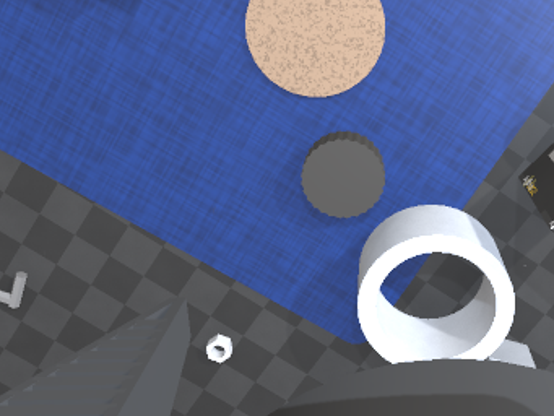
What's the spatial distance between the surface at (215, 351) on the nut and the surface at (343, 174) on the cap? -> A string stretched from the surface at (215, 351) on the nut to the surface at (343, 174) on the cap would measure 17.2 cm.
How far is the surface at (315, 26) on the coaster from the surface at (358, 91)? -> Straight-line distance, the surface at (315, 26) on the coaster to the surface at (358, 91): 5 cm.
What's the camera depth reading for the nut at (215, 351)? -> Seen from the camera, the nut at (215, 351) lies at a depth of 51.9 cm.
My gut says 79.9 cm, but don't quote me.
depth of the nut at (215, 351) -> Relative to the camera, the nut at (215, 351) sits at a depth of 51.9 cm.
